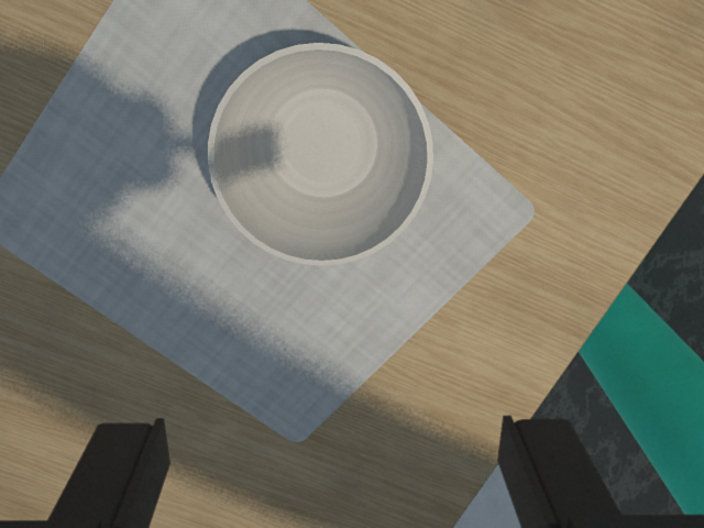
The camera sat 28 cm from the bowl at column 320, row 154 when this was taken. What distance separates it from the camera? 28 cm, as you mentioned.
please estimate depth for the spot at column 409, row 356 32.6 cm.
